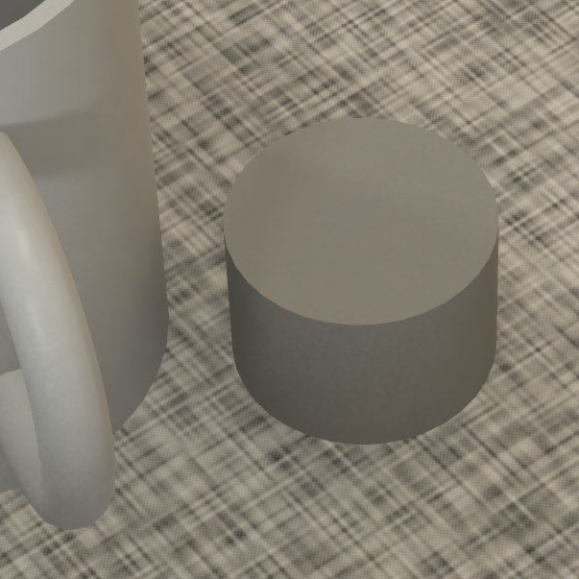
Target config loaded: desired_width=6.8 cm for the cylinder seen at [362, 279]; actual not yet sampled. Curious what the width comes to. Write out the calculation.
Depth: about 47.6 cm
Edge pixels: (228, 281), (496, 281)
Span in the image = 496 - 228 = 268 px
Focal length: about 3310 px
Real span = depth * span in the image / focal length = 47.6 * 268 / 3310 = 3.9 cm
